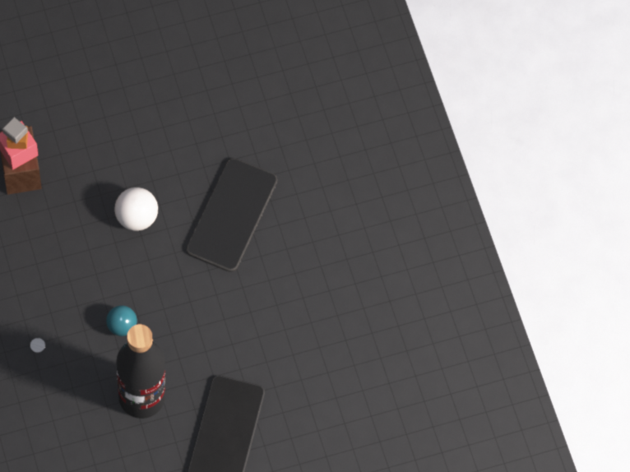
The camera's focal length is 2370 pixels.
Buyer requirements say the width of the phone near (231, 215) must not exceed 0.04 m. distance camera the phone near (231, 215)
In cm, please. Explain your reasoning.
Real span ≈ 7.1 cm
Edge pixels: (207, 203), (255, 225)
Apparent span = √((255 − 207)² + (225 − 203)²) = 53 px
Depth = focal length × real span / apparent span = 2370 × 7.1 / 53 = 317.5 cm
